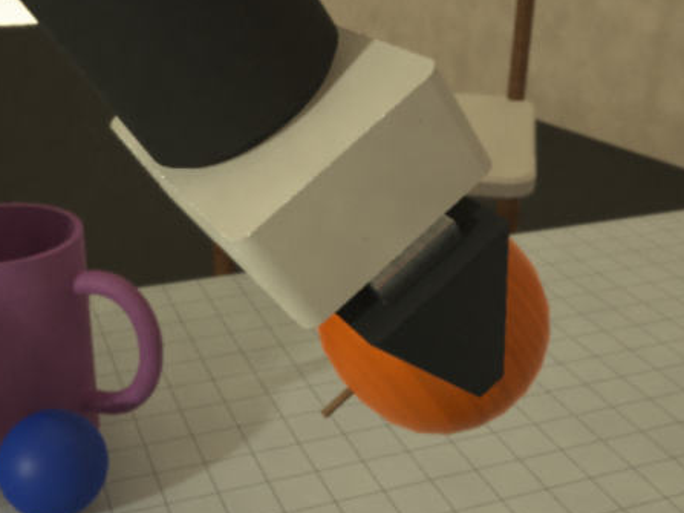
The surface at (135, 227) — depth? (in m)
around 2.228 m
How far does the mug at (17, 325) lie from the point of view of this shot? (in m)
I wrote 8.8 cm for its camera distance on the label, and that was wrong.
around 0.376 m
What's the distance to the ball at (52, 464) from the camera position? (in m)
around 0.356 m
